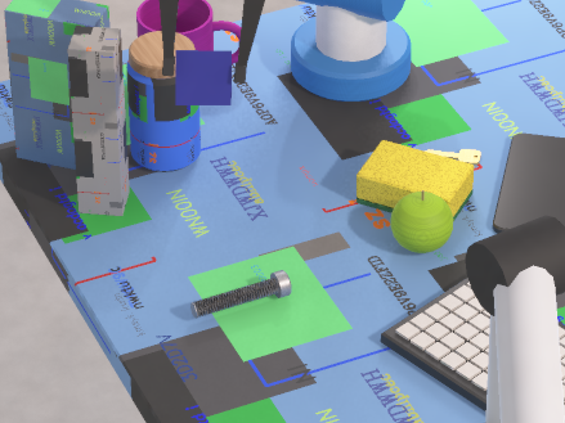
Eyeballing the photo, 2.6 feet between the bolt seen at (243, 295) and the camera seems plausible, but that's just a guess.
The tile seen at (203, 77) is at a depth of 7.8 feet.
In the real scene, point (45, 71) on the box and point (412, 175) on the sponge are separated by 1.2 feet, point to point.
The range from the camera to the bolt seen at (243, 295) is 8 feet.
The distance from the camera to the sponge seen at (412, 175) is 8.4 feet.
